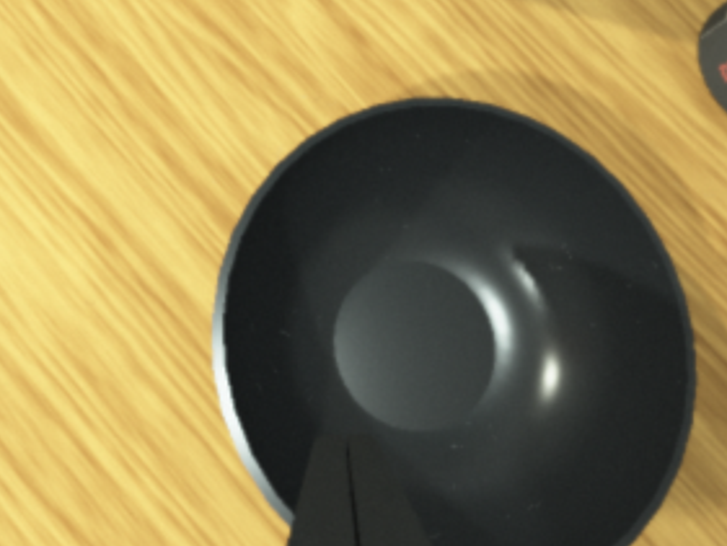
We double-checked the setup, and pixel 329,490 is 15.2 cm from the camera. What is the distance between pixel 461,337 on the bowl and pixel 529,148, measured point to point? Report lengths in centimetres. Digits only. 7.3
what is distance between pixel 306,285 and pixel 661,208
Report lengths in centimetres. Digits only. 14.9
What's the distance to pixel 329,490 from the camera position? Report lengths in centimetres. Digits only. 15.2
